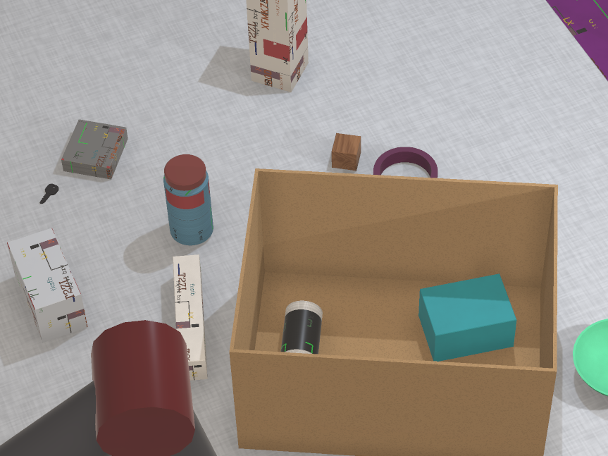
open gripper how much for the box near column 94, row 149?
The box near column 94, row 149 measures 0.08 m across.
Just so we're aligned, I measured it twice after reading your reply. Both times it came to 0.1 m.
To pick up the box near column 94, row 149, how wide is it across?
The true width of the box near column 94, row 149 is 0.1 m.
